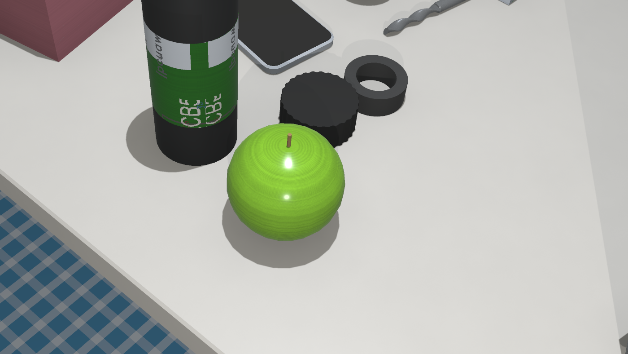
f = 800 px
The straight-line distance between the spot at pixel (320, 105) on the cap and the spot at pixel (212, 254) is 5.6 in.
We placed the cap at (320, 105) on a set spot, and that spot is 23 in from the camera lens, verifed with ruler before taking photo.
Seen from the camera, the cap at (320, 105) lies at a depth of 23 in.
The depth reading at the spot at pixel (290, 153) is 19.3 in.
